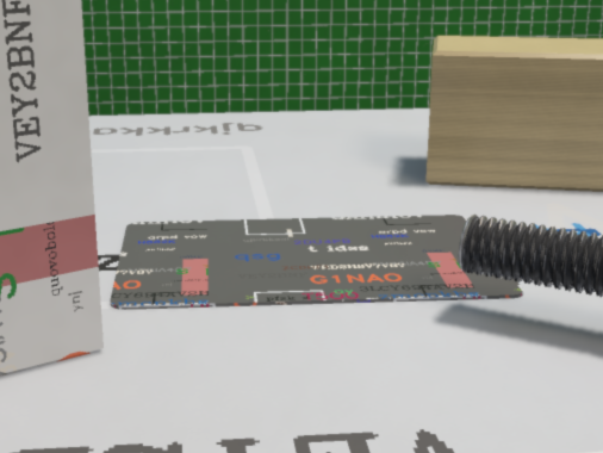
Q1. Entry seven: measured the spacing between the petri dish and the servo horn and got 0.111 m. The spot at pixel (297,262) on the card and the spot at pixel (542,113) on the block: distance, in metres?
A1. 0.093

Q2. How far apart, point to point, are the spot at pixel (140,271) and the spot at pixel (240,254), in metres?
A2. 0.024

